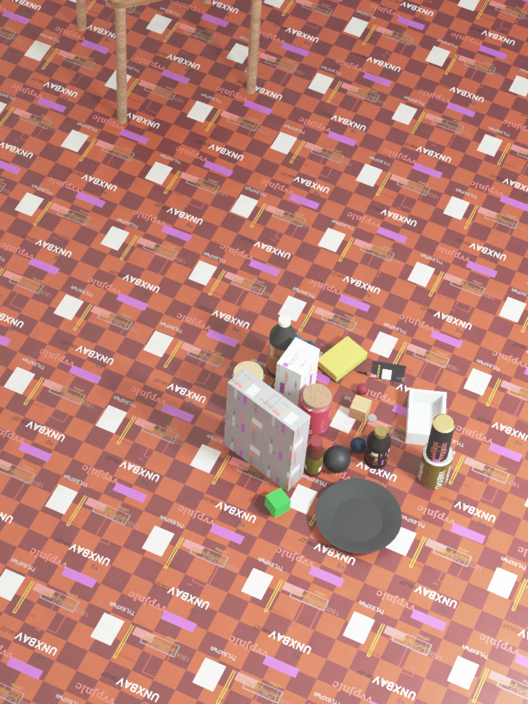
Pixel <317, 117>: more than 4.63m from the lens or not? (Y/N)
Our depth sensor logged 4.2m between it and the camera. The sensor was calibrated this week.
N
